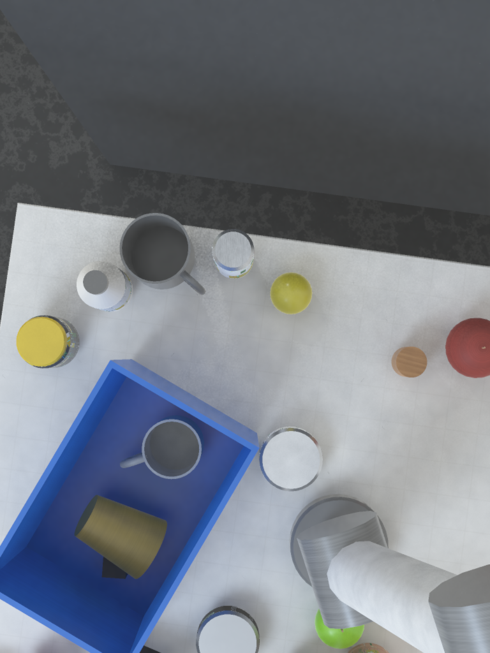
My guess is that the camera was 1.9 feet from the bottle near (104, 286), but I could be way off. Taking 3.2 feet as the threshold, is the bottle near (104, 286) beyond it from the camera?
yes

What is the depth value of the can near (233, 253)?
4.1 feet

